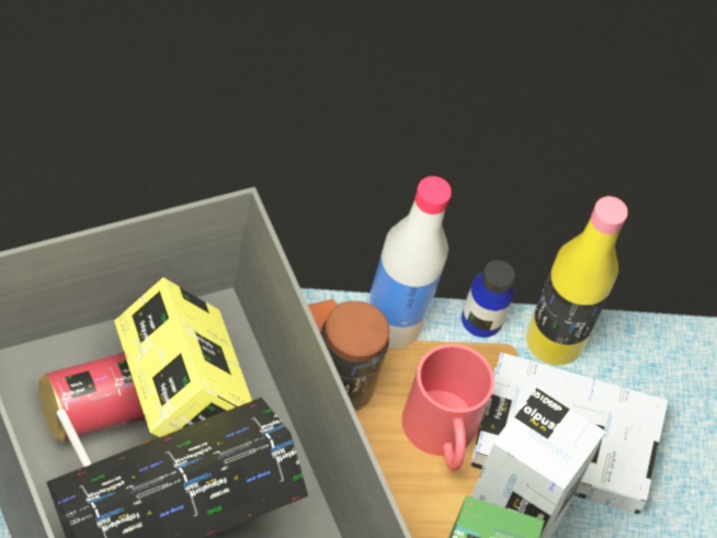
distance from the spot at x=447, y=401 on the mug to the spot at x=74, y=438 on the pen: 0.4 m
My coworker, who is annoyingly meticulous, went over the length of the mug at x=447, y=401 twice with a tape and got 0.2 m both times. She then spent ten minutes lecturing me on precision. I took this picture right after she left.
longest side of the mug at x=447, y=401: 0.2 m
